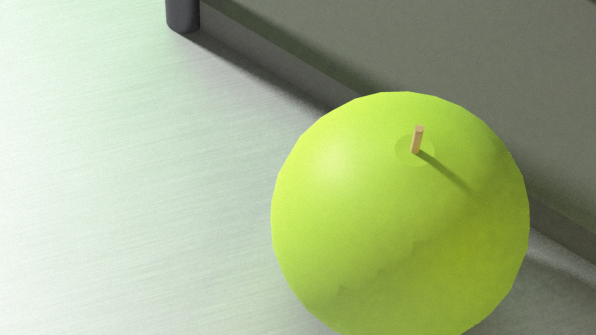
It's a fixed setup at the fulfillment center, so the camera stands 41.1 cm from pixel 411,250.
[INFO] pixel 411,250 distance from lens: 41.1 cm
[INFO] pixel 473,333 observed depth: 48.5 cm
